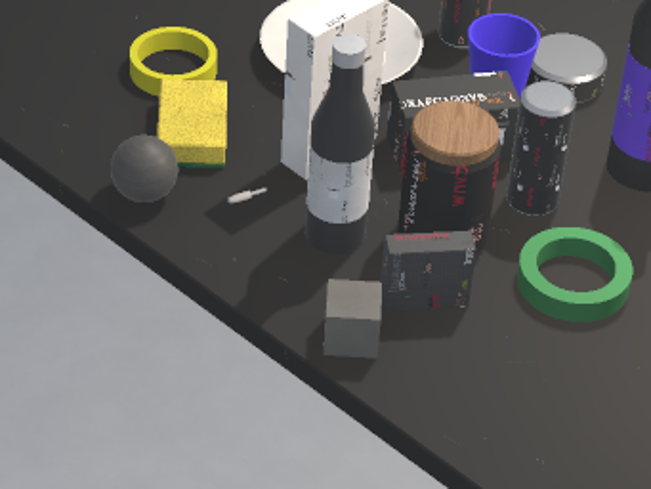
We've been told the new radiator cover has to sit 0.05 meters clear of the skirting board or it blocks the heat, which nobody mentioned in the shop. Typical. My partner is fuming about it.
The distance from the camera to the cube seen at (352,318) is 1.87 meters.
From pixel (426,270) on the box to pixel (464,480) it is 0.22 meters.
